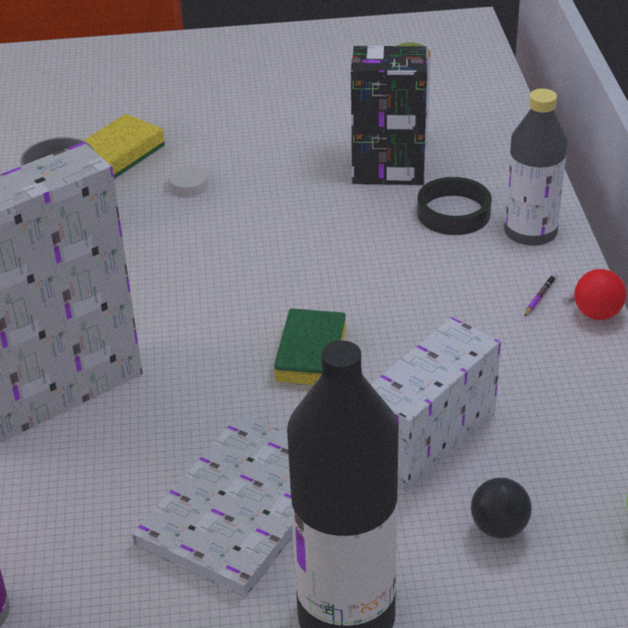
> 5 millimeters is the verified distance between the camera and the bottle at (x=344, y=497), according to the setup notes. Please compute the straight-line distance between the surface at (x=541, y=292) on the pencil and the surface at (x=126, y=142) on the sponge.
about 589 millimeters
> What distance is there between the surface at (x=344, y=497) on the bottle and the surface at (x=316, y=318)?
about 462 millimeters
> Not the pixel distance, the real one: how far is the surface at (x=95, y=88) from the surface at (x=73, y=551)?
about 859 millimeters
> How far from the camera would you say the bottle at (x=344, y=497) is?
Roughly 1052 millimeters. The 5 millimeters figure must have the wrong number or unit.
